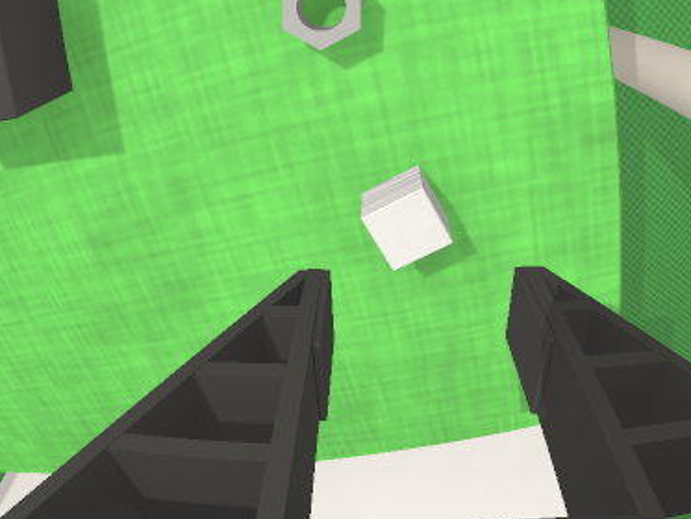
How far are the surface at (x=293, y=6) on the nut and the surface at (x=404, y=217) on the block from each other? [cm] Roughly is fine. The straight-line distance between the surface at (x=293, y=6) on the nut and the surface at (x=404, y=217) on the block is 10 centimeters.
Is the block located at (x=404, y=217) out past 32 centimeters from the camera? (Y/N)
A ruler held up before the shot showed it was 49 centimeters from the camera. Y
